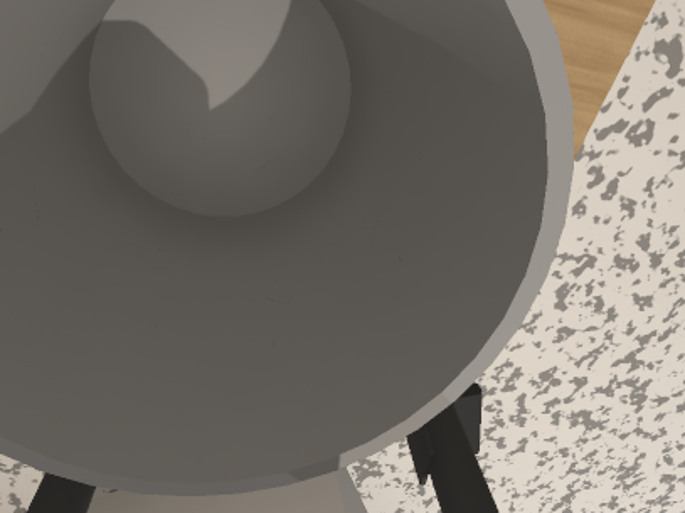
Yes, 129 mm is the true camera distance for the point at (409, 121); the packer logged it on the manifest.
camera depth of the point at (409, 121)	129 mm
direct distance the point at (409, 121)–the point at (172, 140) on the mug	107 mm
